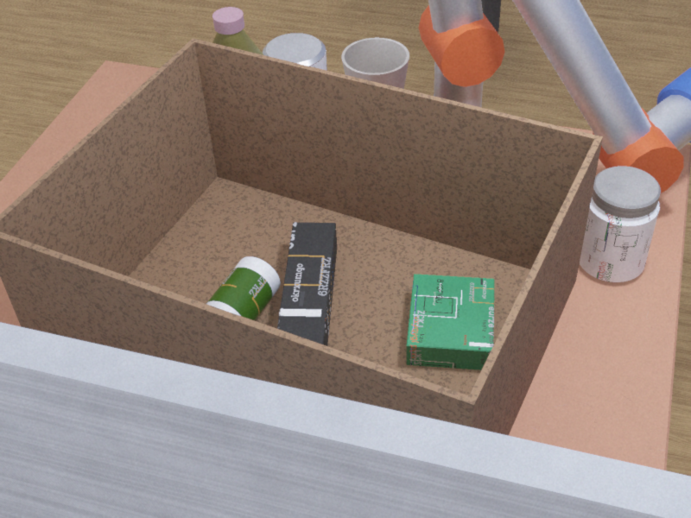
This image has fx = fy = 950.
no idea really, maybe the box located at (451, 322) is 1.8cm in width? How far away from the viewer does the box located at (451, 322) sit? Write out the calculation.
Real size ≈ 7.3 cm
Opposite edges: (410, 318), (493, 324)
Apparent size = √((493 − 410)² + (324 − 318)²) = 83 px
Distance = focal length × real size / apparent size = 950 × 7.3 / 83 = 83.6 cm
